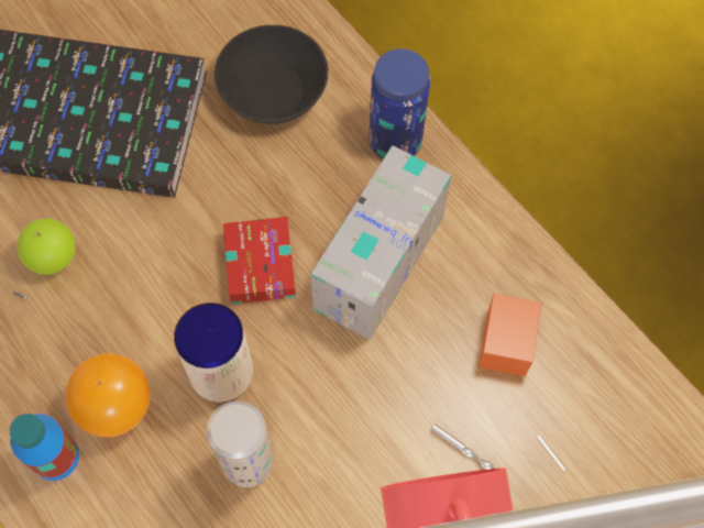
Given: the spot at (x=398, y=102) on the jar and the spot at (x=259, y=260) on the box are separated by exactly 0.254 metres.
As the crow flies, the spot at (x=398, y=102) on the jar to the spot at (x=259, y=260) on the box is 0.254 metres.
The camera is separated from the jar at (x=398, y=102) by 1.275 metres.
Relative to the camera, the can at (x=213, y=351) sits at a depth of 1.159 metres.
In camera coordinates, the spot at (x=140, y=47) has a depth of 1.475 metres.
